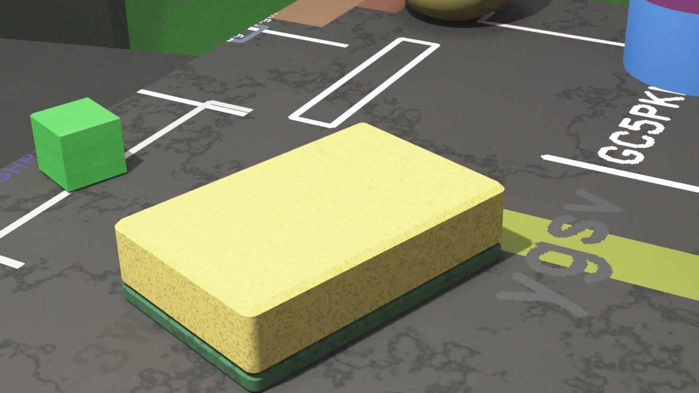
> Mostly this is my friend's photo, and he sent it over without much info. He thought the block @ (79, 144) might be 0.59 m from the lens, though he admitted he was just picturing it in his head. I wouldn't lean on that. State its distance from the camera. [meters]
0.441
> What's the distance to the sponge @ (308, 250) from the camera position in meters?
0.348
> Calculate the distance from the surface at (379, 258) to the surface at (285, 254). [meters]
0.03
